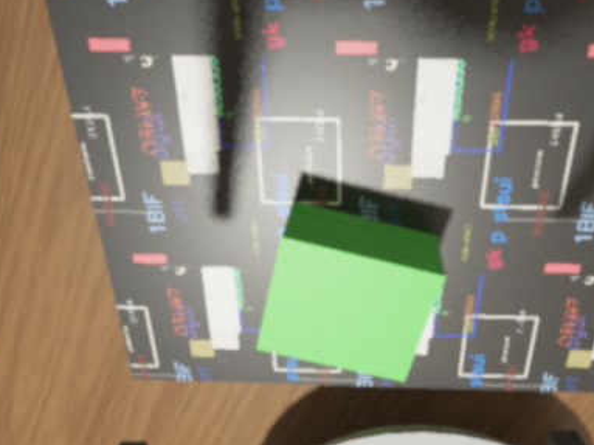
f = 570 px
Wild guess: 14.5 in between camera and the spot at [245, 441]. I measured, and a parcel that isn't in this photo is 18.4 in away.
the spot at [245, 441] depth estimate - 11.8 in
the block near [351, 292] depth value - 7.5 in
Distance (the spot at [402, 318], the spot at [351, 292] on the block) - 0.8 in
